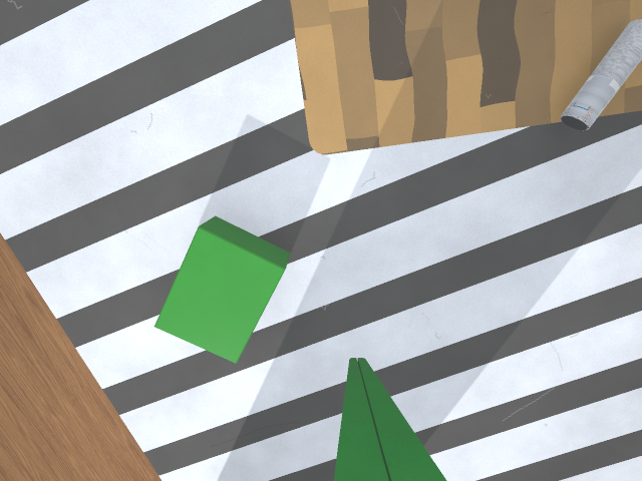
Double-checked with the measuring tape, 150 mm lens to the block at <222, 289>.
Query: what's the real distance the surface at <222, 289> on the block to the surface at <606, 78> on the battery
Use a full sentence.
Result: The surface at <222, 289> on the block and the surface at <606, 78> on the battery are 177 mm apart.
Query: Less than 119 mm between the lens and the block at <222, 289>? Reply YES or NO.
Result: NO
